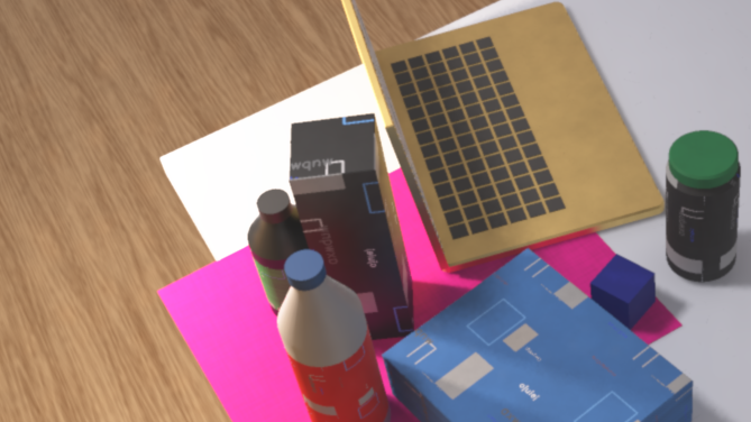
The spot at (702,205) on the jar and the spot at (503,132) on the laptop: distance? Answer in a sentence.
That's roughly 27.9 cm.
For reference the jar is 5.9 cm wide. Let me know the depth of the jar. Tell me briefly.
114.5 cm.
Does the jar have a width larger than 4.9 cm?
yep
